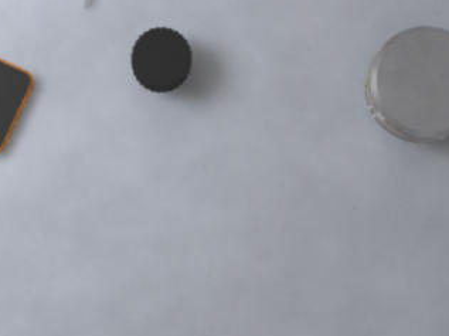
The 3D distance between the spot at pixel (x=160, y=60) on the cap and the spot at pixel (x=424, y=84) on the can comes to 196 mm.
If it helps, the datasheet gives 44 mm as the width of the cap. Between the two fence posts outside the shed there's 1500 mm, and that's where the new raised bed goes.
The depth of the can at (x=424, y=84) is 1024 mm.
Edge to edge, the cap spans 44 mm.
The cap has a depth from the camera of 1031 mm.
